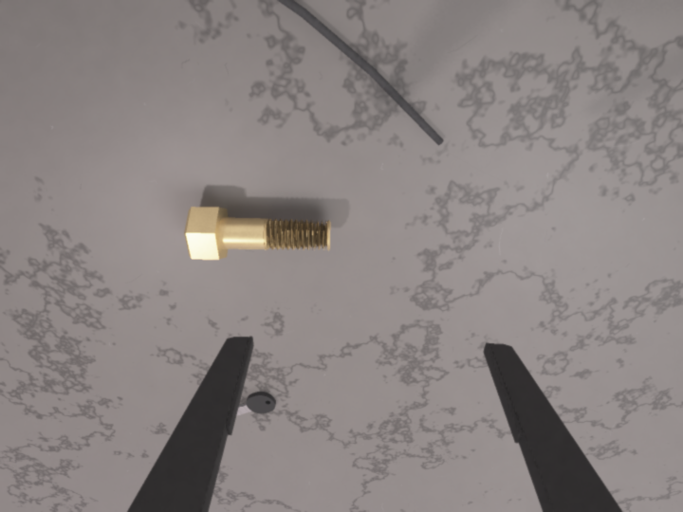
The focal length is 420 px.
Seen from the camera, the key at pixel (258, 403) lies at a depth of 0.298 m.
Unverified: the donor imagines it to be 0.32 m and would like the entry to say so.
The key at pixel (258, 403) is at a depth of 0.298 m.
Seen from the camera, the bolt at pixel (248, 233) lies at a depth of 0.201 m.
